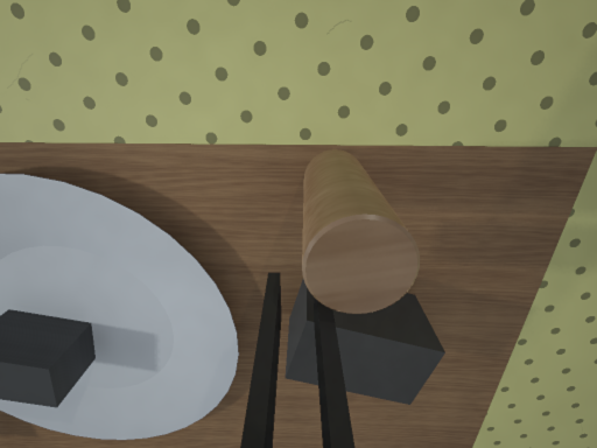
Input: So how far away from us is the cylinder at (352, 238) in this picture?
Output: 77 mm
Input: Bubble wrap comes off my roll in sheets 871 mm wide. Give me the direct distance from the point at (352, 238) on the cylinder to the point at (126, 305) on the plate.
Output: 181 mm
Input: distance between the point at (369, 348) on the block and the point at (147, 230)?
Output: 132 mm
